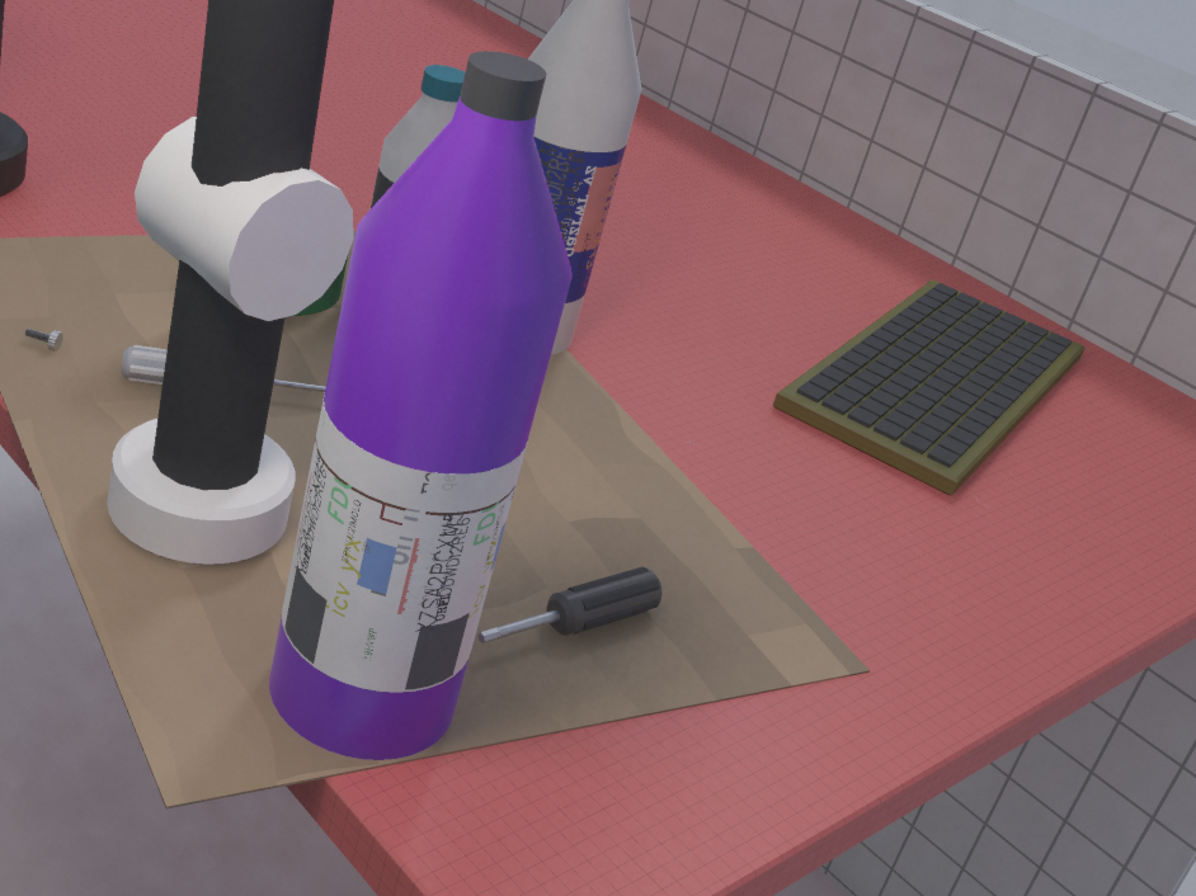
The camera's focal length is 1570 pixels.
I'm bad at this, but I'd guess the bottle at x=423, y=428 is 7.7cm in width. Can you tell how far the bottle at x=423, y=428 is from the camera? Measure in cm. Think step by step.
Real span ~ 8.4 cm
Edges: (328, 380), (530, 430)
Span in pixels = sqrt((530 - 328)**2 + (430 - 380)**2) = 208 px
Depth = focal length * real span / span in pixels = 1570 * 8.4 / 208 = 63.4 cm
